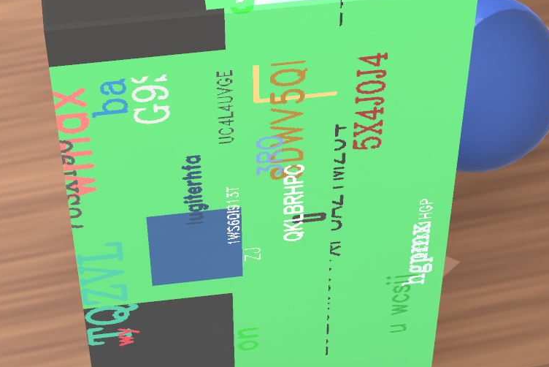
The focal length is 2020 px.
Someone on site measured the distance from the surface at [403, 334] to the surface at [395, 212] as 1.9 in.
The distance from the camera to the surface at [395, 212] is 16.1 in.
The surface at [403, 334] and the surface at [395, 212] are 1.9 in apart.
